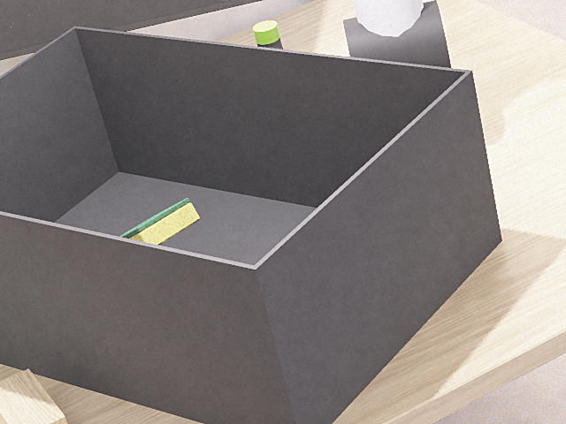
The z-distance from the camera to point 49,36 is 7.4 ft.
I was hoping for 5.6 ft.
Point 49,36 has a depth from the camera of 7.4 ft.
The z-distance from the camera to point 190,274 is 5.2 ft.
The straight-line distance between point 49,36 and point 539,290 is 2.7 ft.
